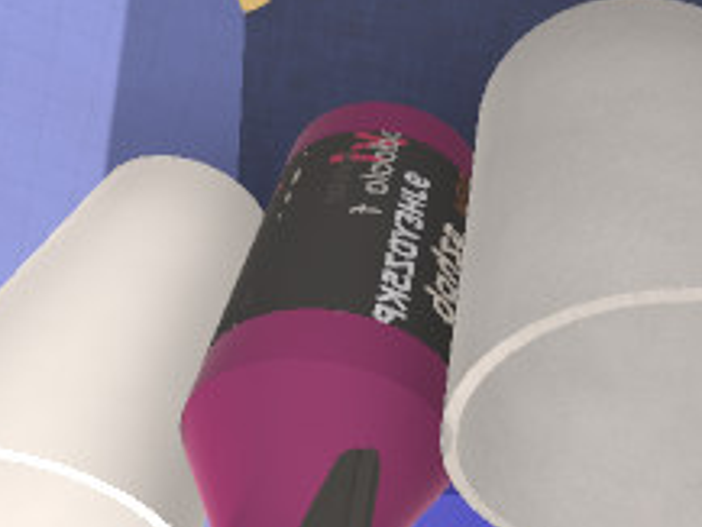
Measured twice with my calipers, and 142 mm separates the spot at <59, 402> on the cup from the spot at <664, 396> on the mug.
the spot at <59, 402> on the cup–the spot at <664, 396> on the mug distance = 142 mm.
